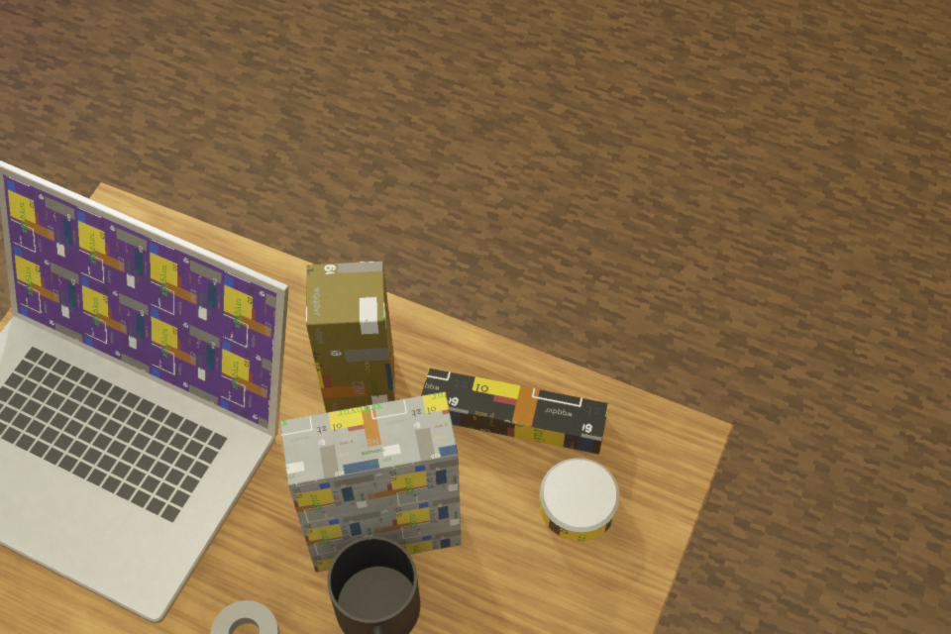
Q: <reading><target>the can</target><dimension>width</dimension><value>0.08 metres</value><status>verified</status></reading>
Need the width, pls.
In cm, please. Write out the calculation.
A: Real size = 8.0 cm (as stated)
Answer: 8.0 cm
